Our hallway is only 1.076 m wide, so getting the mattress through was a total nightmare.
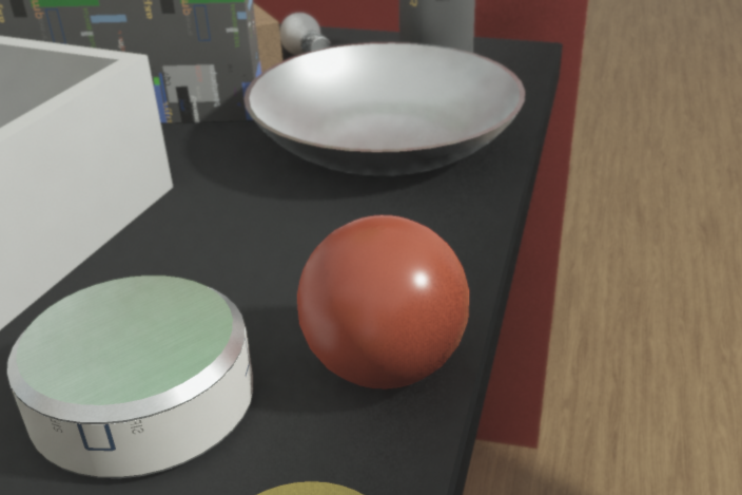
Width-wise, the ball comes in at 0.063 m.
